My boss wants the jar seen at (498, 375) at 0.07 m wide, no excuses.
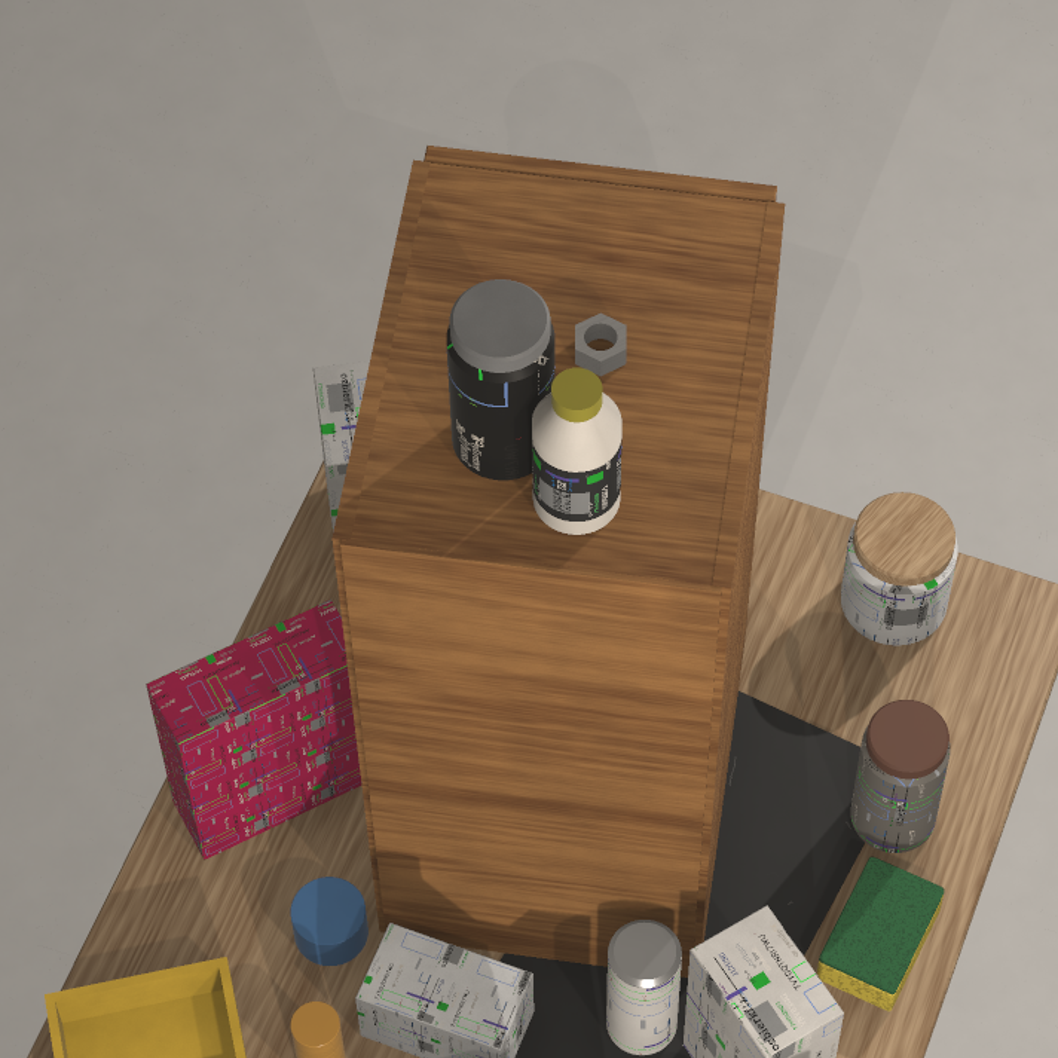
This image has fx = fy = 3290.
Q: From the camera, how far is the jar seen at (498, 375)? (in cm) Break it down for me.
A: Real size ≈ 6.2 cm
Edge pixels: (450, 382), (555, 376)
Apparent size = sqrt((555 - 450)^2 + (382 - 376)^2) = 105 px
Depth = focal length * real size / apparent size = 3290 * 6.2 / 105 = 194.3 cm
